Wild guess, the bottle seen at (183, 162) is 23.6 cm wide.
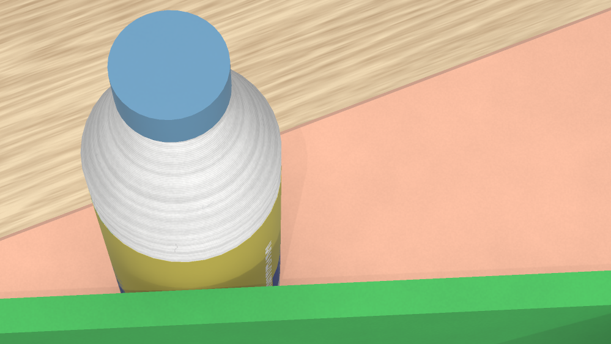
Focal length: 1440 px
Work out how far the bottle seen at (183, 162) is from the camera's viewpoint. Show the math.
Physical span ≈ 5.5 cm
Opposite edges: (80, 154), (281, 145)
Apparent span = √((281 − 80)² + (154 − 145)²) = 201 px
Distance = focal length × physical span ÷ apparent span = 1440 × 5.5 ÷ 201 = 39.4 cm
